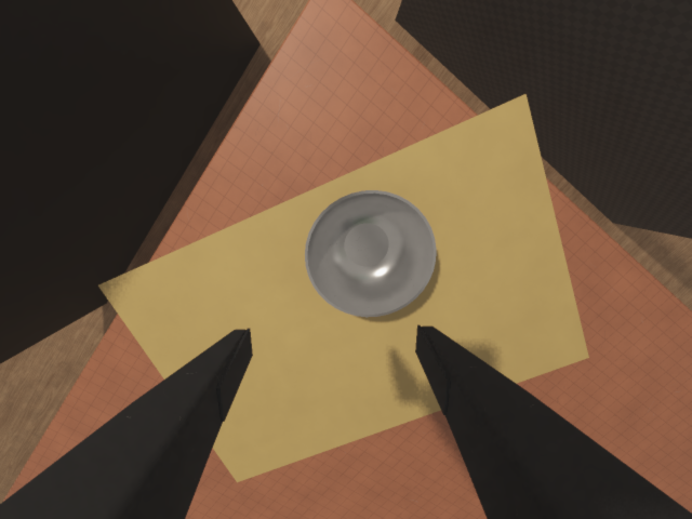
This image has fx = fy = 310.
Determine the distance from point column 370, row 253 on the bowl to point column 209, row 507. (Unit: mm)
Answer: Approximately 499 millimeters
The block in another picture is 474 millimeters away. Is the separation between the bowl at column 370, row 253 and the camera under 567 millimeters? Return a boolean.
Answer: True
